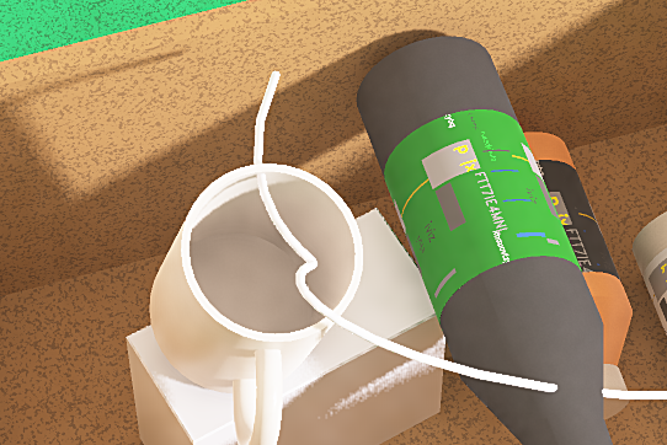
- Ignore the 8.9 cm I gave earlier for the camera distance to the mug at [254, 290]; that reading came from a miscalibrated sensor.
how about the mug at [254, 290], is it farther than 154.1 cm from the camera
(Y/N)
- N
